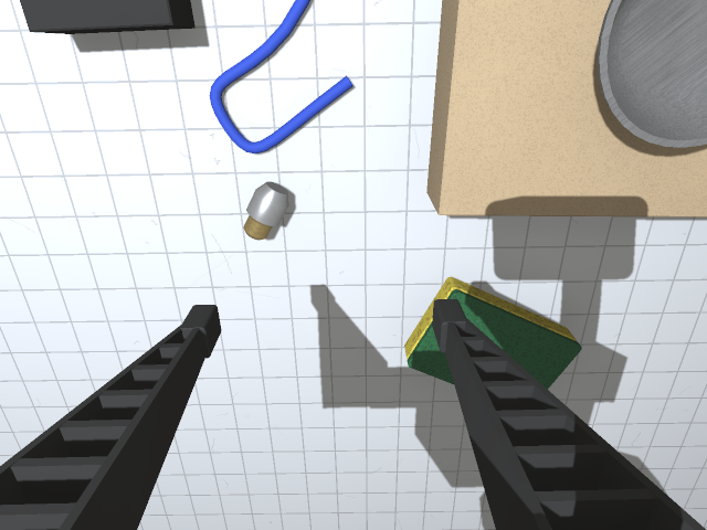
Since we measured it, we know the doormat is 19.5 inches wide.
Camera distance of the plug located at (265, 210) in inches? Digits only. 10.2
